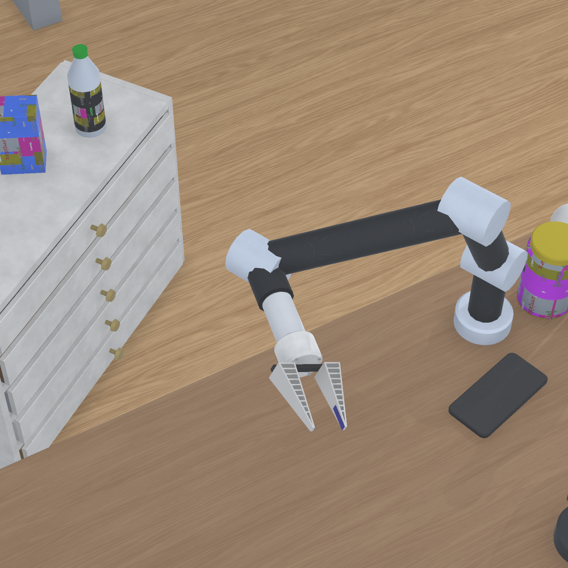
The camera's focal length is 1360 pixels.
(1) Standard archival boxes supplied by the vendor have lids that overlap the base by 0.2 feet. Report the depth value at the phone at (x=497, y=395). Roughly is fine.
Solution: 6 feet
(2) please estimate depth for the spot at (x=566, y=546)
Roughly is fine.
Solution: 6 feet
